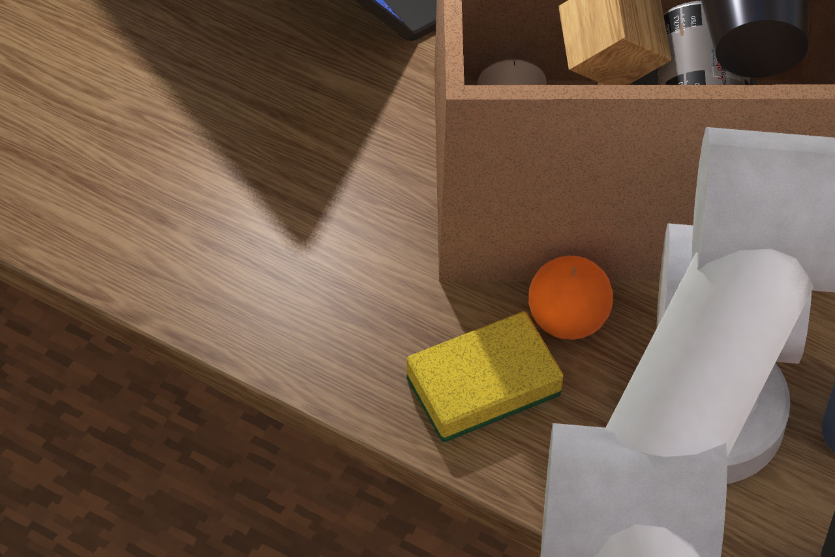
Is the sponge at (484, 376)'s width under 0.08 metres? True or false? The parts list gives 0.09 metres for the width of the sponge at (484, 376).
false
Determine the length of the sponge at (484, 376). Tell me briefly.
0.13 metres.
